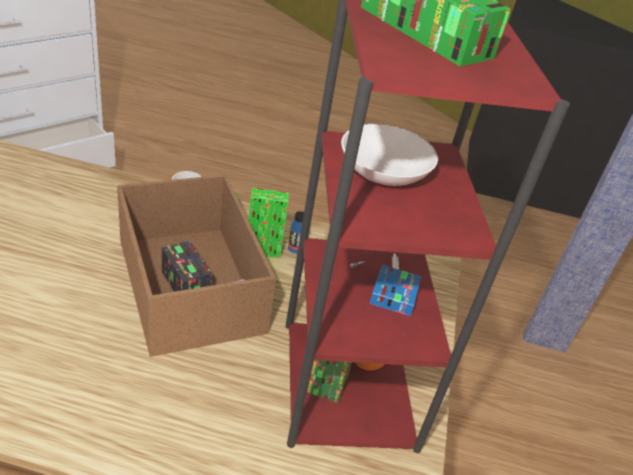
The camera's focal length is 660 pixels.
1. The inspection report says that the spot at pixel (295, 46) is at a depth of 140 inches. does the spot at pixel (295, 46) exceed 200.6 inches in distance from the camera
No
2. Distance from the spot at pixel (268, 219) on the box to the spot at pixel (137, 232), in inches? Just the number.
10.9
